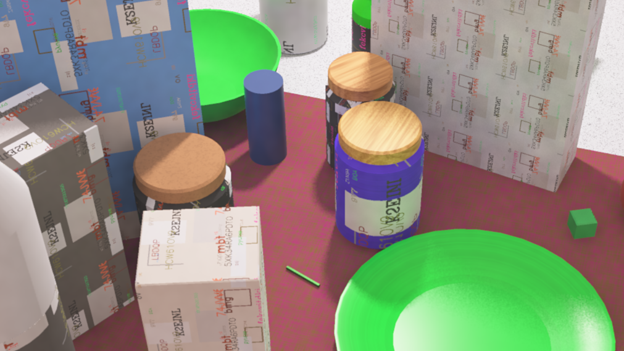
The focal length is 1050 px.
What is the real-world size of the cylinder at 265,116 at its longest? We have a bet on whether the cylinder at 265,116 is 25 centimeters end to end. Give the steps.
Distance ≈ 98.8 cm
Edges: (262, 70), (270, 164)
Span in pixels = √((270 − 262)² + (164 − 70)²) = 94 px
Actual span = distance × span in pixels ÷ focal length = 98.8 × 94 ÷ 1050 = 8.8 cm
